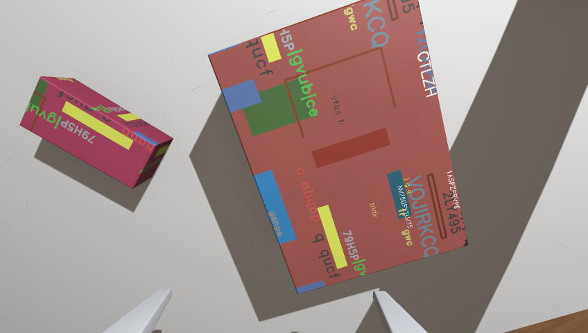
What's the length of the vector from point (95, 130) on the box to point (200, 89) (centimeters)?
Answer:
7.5 cm.
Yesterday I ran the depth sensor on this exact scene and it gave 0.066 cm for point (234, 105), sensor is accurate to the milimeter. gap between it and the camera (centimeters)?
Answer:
It looks closer to 15.6 cm, so I'd double-check that 0.066 cm.
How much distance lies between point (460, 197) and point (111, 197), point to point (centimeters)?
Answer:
28.6 cm.
